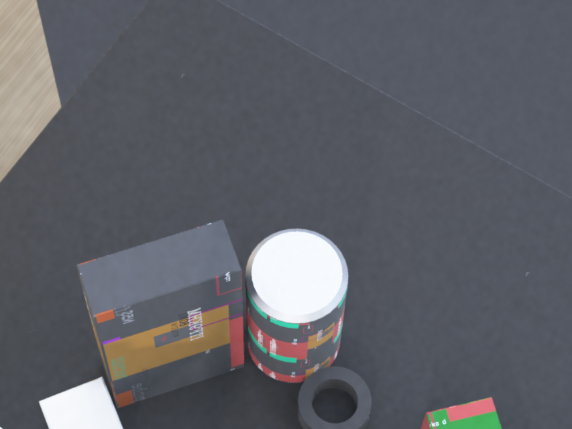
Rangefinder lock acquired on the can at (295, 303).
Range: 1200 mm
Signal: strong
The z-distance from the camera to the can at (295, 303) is 1200 mm.
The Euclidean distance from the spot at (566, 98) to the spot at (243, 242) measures 1283 mm.
